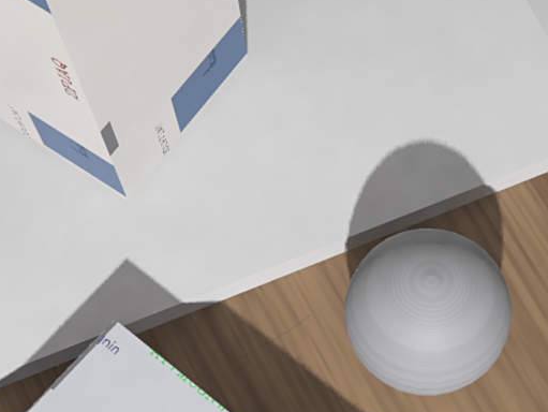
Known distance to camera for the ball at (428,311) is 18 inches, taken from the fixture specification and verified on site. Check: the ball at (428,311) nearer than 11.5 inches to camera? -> no
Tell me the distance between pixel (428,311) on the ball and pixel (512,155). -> roughly 4.5 inches
